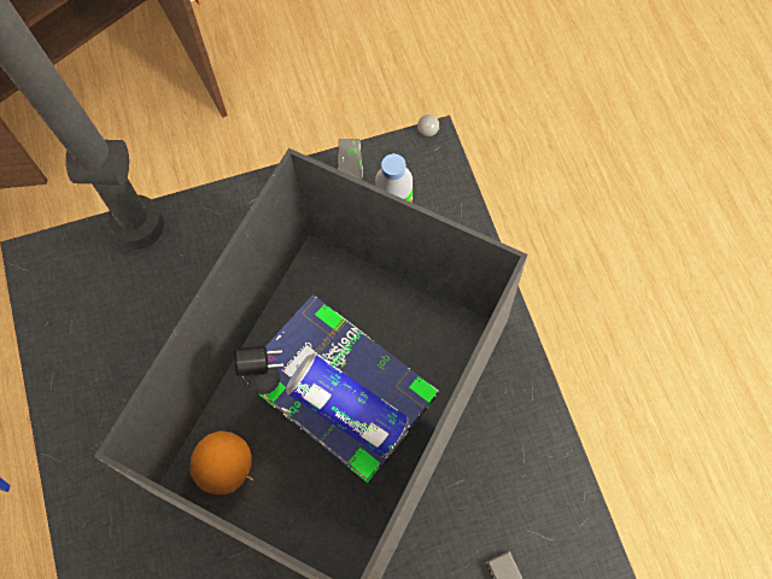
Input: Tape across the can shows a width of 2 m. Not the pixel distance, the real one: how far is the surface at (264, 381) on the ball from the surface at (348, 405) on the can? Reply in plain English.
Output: roughly 4.3 inches
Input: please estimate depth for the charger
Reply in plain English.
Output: I'd estimate 39.3 inches.
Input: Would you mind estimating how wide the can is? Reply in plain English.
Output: 2 m can't be right. It looks like about 2 inches.
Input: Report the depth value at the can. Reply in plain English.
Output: 38.2 inches, roughly.
